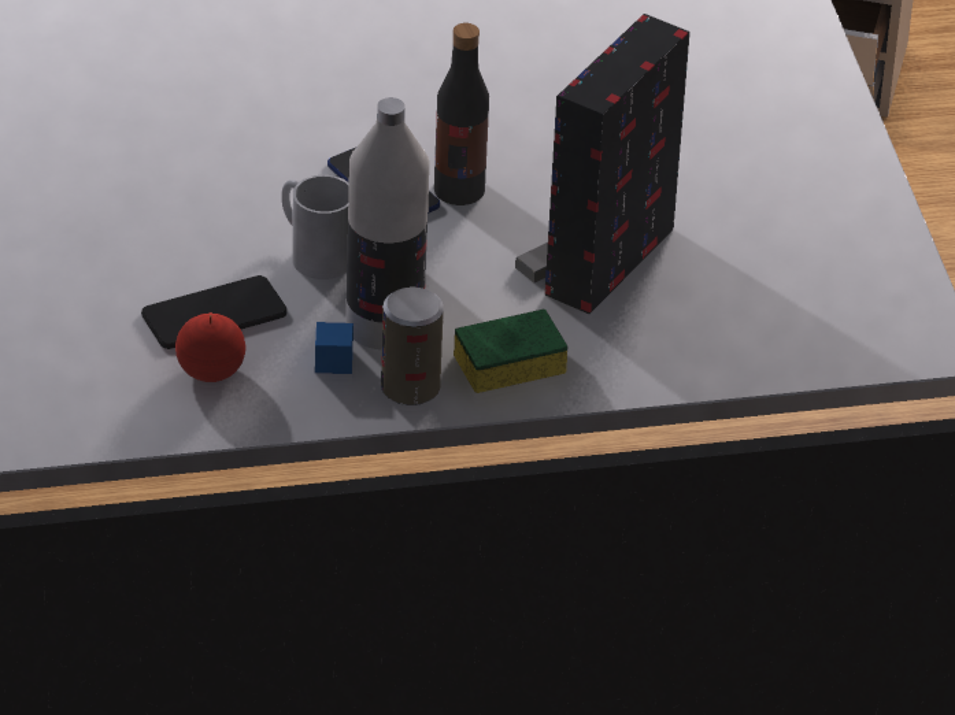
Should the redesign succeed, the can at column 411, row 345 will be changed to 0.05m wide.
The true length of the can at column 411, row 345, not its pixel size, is 0.13m.
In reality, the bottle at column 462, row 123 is 0.06m wide.
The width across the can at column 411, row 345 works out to 0.06m.
